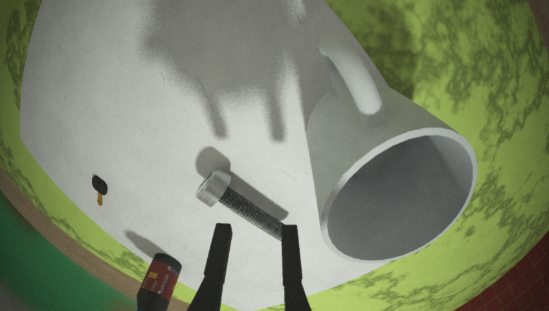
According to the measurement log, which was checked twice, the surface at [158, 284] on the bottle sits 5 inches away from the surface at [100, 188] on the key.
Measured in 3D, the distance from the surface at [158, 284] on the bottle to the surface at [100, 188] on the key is 5 inches.
